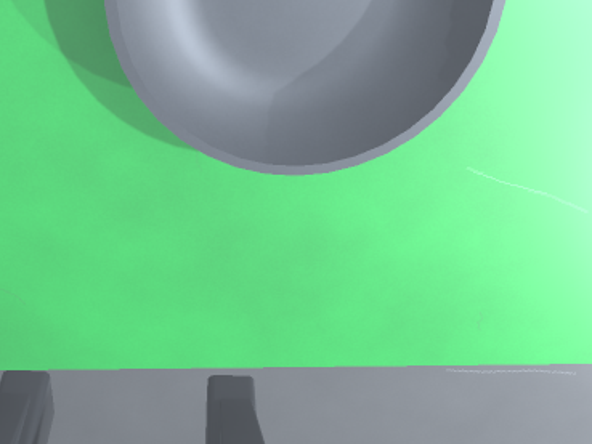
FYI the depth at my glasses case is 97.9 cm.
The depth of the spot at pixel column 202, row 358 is 25.3 cm.
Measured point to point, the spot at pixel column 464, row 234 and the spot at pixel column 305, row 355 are 7 cm apart.
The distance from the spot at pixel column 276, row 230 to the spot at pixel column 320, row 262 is 1.9 cm.
